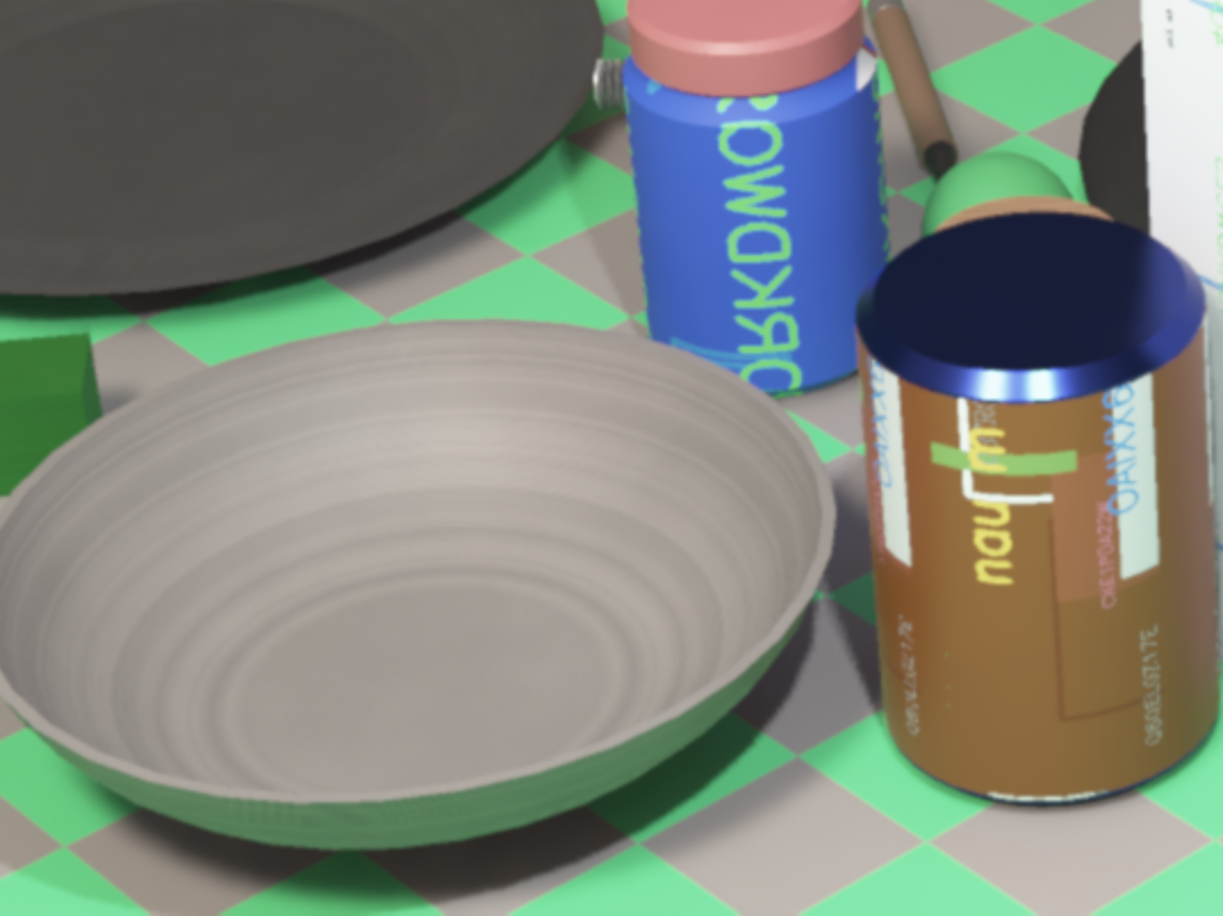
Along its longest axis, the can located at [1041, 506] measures 12.6 cm.
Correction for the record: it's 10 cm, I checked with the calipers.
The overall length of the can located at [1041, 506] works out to 10 cm.
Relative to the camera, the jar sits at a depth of 94.1 cm.
